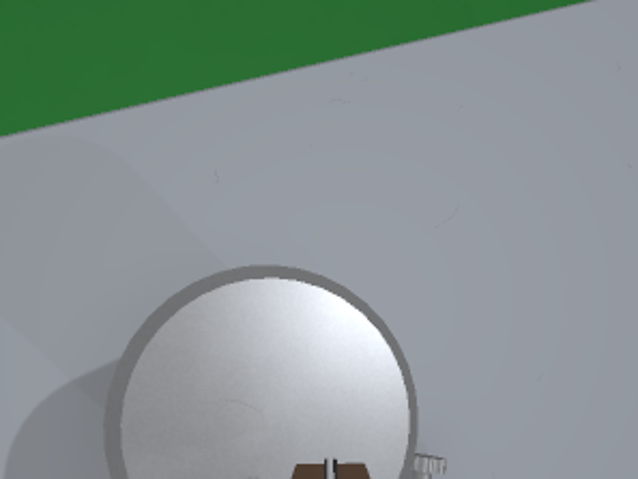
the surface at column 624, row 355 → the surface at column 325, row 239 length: 164 mm
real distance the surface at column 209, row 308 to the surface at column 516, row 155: 213 mm
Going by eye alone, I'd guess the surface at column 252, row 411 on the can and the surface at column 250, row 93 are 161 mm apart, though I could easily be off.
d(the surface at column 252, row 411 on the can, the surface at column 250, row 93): 175 mm
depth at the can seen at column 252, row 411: 121 mm
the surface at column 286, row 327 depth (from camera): 127 mm
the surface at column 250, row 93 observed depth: 261 mm
